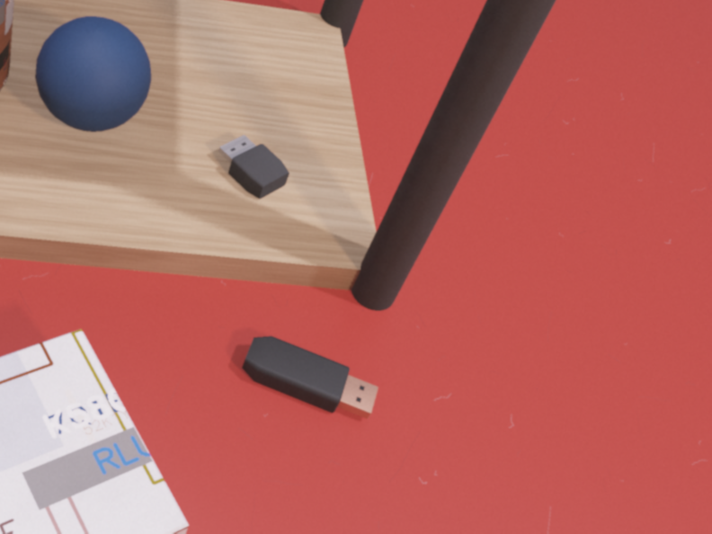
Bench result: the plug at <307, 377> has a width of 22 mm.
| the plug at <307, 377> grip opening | 22 mm. |
